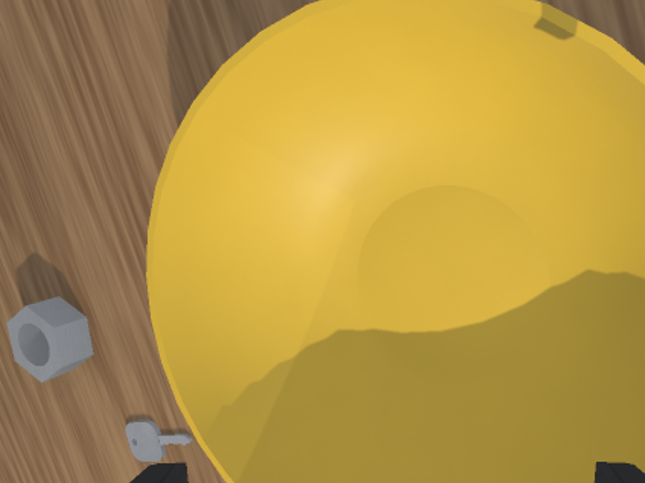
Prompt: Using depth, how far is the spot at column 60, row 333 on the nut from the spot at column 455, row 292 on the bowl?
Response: I get 21.7 cm.

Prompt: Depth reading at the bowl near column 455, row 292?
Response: Roughly 21.6 cm from the viewpoint.

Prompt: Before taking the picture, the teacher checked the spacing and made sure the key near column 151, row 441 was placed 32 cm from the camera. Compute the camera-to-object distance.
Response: 32 cm.

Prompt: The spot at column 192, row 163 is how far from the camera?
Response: That's 20.3 cm.

